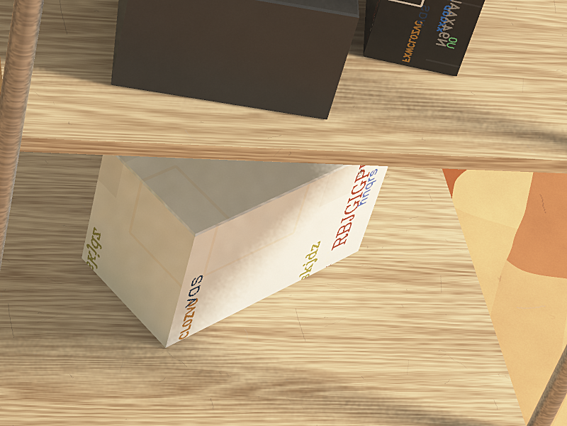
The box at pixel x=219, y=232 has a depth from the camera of 83 cm.
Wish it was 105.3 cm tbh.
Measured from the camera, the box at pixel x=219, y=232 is 83 cm away.
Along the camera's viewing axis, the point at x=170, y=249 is 83.6 cm out.
